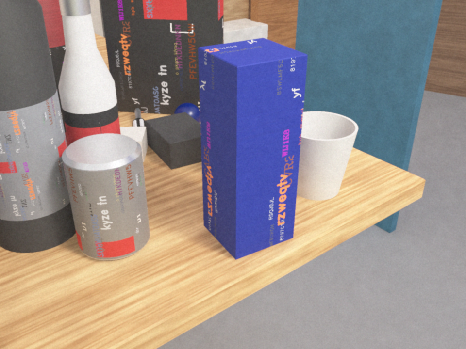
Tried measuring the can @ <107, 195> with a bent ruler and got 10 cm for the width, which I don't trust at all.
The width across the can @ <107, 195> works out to 7 cm.
